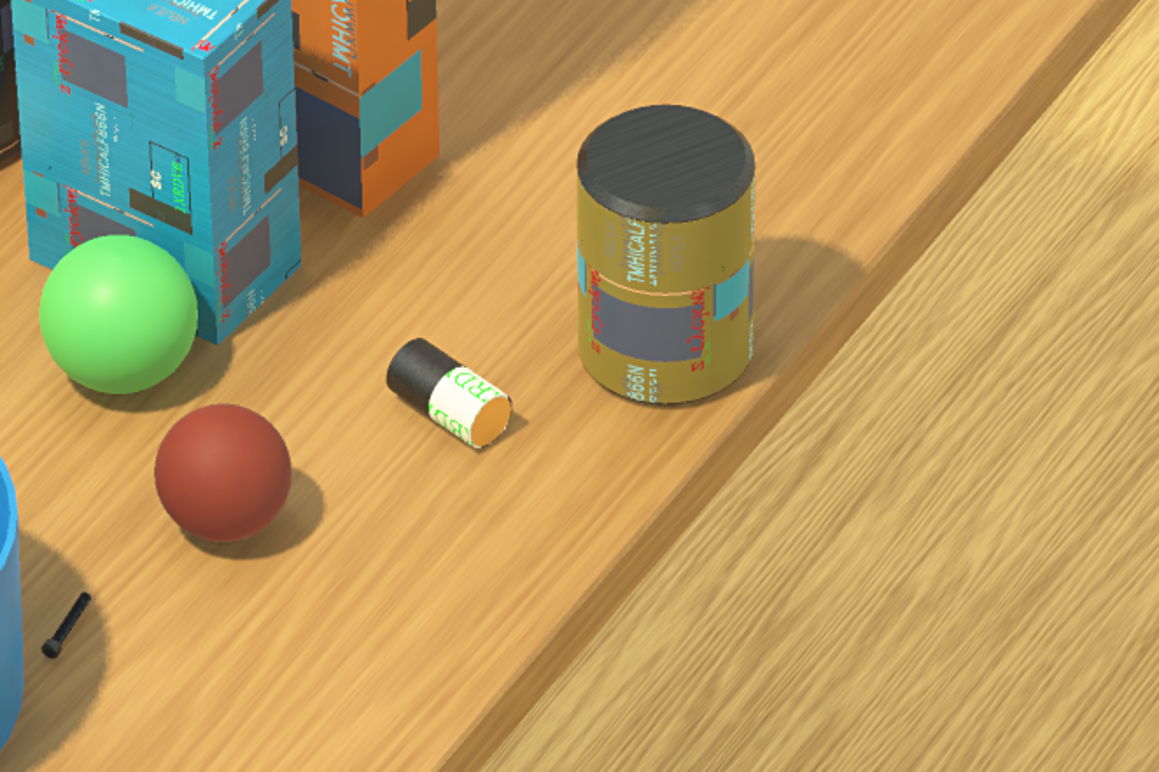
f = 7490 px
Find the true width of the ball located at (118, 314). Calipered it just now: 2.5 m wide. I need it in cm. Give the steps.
2.5 m can't be right, so I'll go by the picture.
Depth ≈ 313.1 cm
Opposite edges: (63, 369), (174, 258)
Span in pixels = √((174 - 63)² + (369 - 258)²) = 157 px
True span = depth × span in pixels / focal length = 313.1 × 157 / 7490 = 6.6 cm
